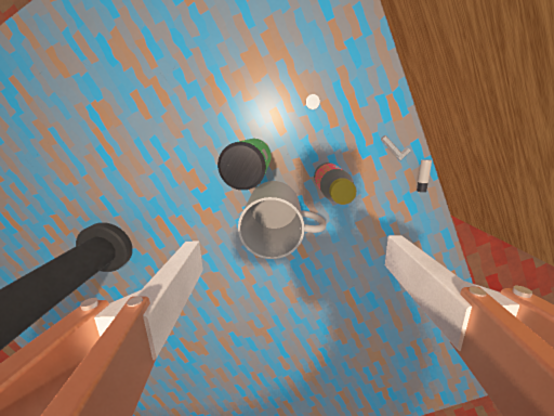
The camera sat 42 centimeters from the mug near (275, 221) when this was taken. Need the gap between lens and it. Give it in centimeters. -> 42
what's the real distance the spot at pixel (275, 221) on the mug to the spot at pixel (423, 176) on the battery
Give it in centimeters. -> 24.8
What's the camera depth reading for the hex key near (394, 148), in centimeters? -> 37.5
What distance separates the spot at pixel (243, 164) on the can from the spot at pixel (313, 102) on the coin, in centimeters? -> 17.6
